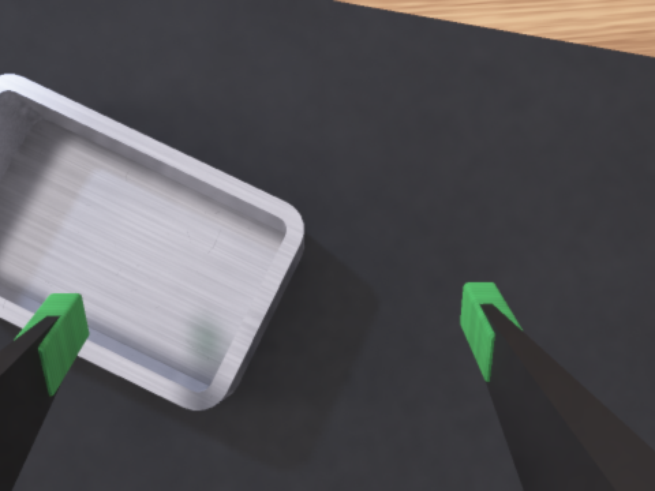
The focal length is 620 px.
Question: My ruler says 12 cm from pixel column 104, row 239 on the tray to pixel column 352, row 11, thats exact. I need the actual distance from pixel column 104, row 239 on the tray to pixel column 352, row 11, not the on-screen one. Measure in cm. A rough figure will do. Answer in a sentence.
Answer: A straight line from pixel column 104, row 239 on the tray to pixel column 352, row 11 would be 12 cm long.

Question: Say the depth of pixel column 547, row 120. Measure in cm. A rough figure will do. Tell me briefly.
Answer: Pixel column 547, row 120 sits 22 cm from the camera.

